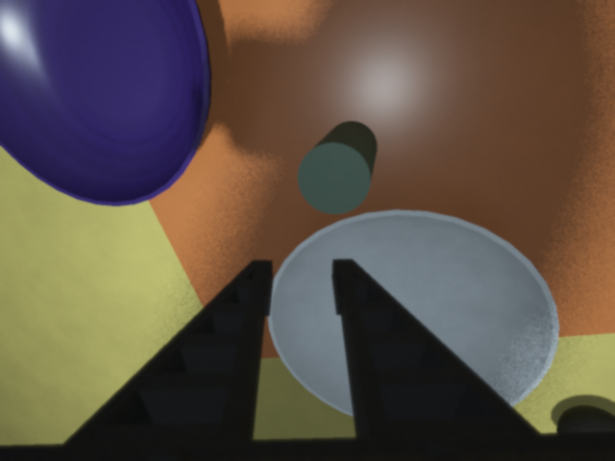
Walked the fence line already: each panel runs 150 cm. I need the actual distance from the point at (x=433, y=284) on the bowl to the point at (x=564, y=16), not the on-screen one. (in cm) 15.6 cm
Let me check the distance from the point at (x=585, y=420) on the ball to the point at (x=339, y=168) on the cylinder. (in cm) 24.4 cm
